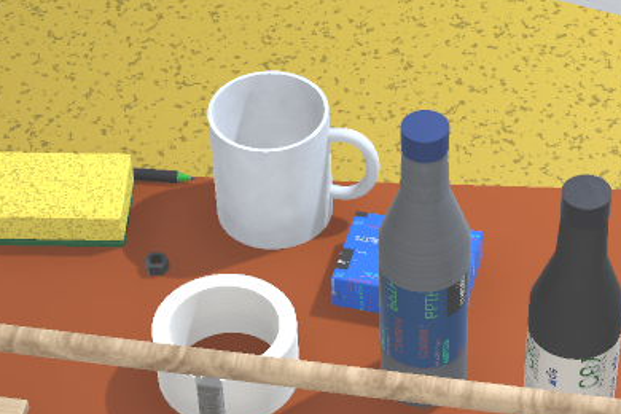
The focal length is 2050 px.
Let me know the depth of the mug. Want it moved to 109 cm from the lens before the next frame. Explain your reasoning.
Real span: about 12.4 cm
Edge pixels: (213, 96), (329, 219)
Apparent span = sqrt((329 - 213)^2 + (219 - 96)^2) = 169 px
Distance from the camera = focal length * real span / apparent span = 2050 * 12.4 / 169 = 150.4 cm
